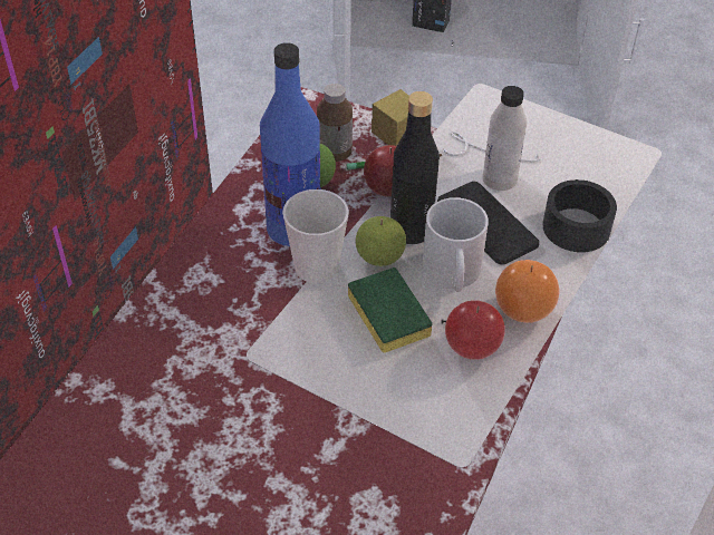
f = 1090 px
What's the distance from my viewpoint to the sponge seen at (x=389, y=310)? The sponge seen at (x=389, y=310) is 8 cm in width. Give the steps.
Physical size ≈ 8.0 cm, as given
Endpoints: (365, 324), (413, 294)
Apparent size = √((413 - 365)² + (324 - 294)²) = 57 px
Depth = focal length × physical size / apparent size = 1090 × 8.0 / 57 = 153.0 cm
